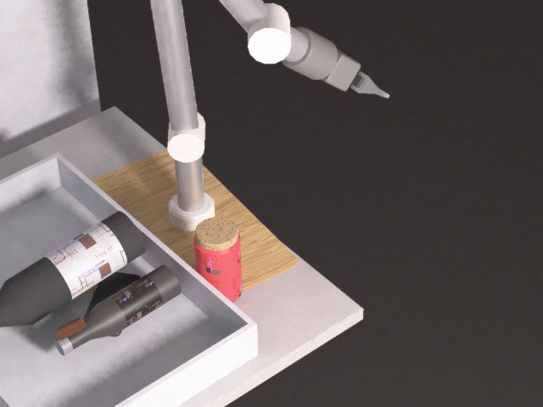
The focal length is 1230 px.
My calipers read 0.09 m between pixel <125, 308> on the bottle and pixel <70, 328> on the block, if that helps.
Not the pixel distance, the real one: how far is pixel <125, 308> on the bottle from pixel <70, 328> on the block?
Straight line: 0.09 m.

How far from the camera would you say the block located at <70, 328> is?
The camera is 1.74 m from the block located at <70, 328>.

